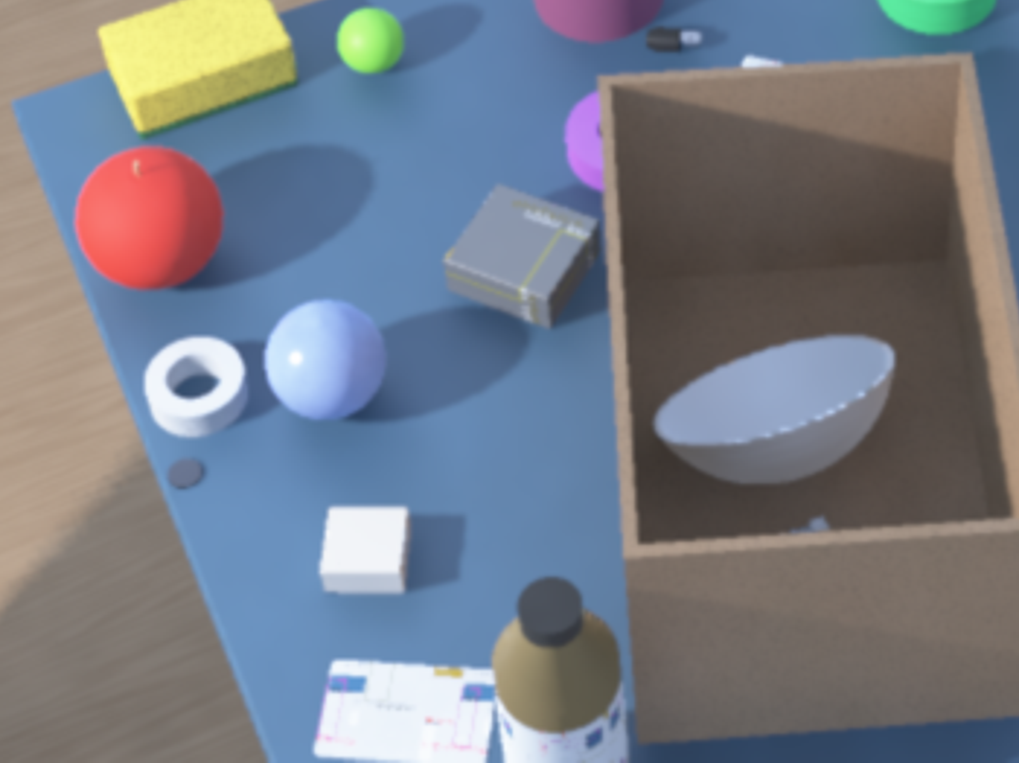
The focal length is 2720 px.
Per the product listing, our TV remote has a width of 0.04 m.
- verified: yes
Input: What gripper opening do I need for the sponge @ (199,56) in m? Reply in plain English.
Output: I'd say 0.07 m.
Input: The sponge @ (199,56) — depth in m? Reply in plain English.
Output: I'd estimate 1.64 m.
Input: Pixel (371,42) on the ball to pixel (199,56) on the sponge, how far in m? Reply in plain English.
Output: I'd say 0.1 m.
